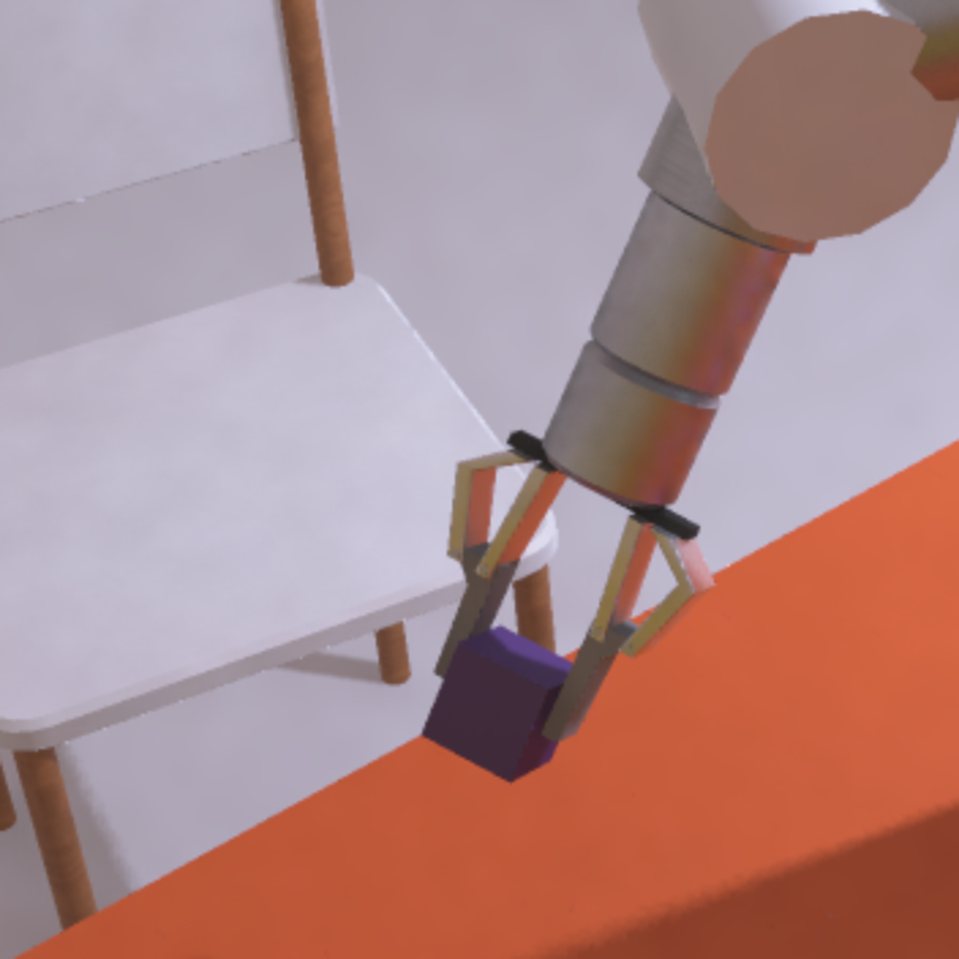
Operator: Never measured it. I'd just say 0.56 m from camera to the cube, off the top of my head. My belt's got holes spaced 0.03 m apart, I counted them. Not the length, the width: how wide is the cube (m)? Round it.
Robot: 0.05 m
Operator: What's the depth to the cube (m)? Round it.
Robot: 1.13 m
